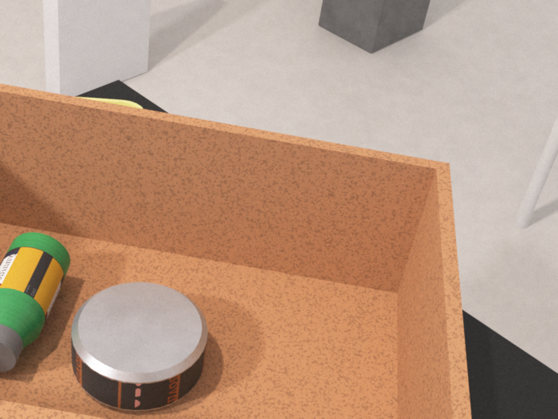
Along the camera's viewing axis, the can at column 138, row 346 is 53 cm out.
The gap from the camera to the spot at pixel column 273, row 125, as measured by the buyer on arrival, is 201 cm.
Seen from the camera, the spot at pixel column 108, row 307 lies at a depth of 54 cm.
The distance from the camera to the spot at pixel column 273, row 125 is 201 cm.
